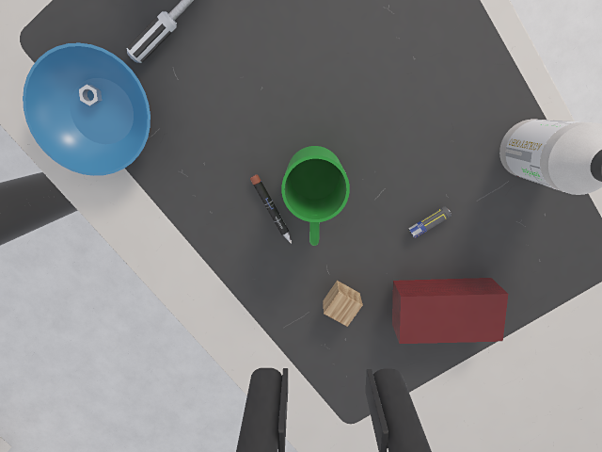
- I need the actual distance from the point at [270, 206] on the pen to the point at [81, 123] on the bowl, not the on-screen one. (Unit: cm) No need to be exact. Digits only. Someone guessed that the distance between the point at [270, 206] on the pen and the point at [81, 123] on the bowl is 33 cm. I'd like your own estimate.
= 23
